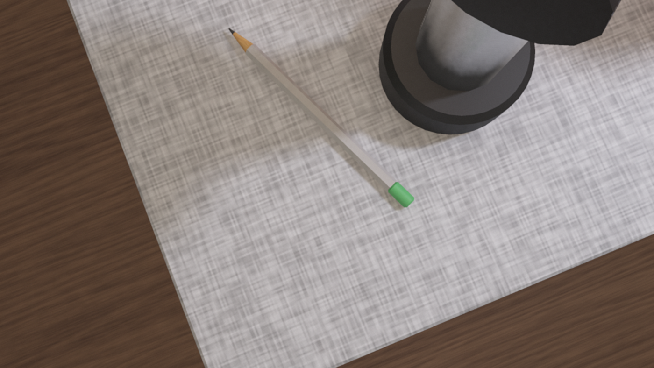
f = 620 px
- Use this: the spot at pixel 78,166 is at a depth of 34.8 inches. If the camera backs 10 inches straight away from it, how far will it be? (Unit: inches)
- That comes to 44.8 inches.
